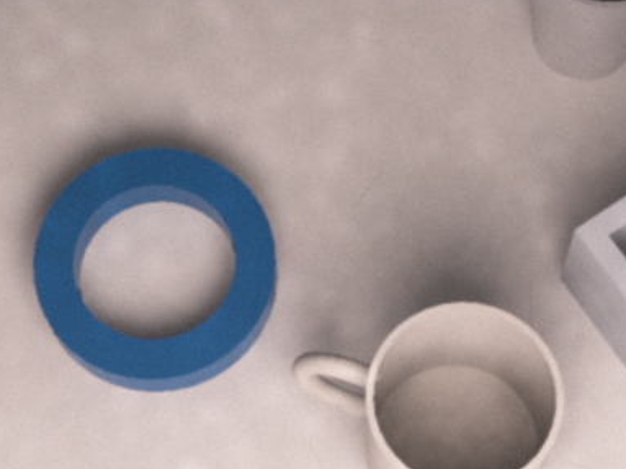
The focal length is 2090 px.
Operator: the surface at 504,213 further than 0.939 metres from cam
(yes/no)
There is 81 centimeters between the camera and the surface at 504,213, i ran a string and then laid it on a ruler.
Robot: no
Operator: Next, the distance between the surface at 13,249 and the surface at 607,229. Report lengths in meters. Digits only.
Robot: 0.23
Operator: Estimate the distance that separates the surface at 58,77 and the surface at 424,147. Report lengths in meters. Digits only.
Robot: 0.148
